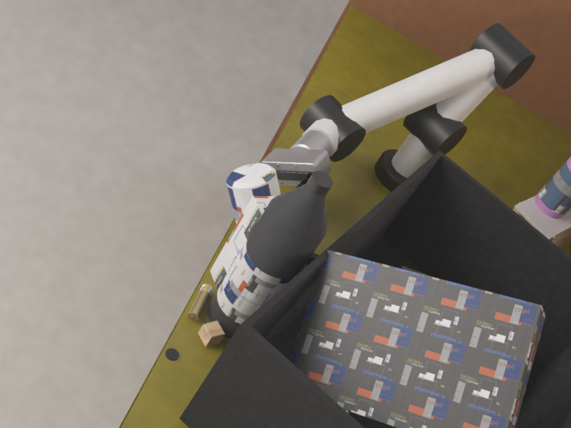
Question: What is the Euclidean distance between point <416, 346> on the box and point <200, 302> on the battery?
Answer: approx 35.8 centimeters

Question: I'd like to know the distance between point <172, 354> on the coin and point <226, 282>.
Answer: Estimated: 12.7 centimeters.

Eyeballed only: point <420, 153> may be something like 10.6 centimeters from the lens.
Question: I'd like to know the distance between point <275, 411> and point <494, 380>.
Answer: 26.6 centimeters

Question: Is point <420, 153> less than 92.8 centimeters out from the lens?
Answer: No.

